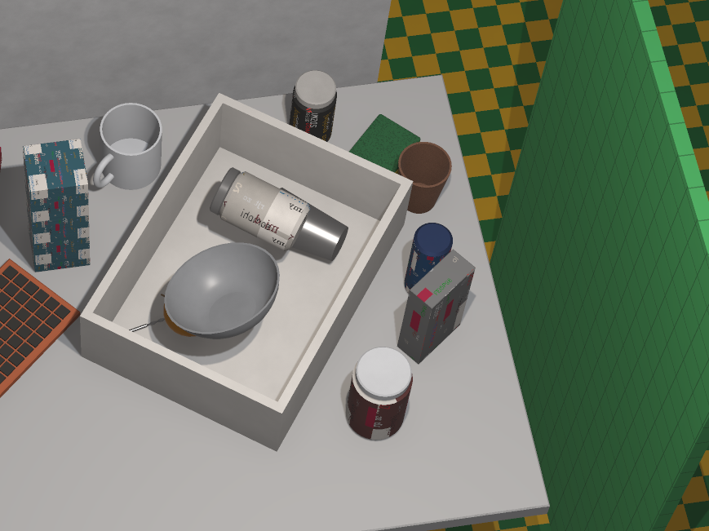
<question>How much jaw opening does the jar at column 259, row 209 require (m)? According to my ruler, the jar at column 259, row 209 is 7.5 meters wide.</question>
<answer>7.5 meters can't be right. It looks like about 0.07 meters.</answer>
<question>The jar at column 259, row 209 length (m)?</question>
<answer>It measures roughly 0.13 meters.</answer>
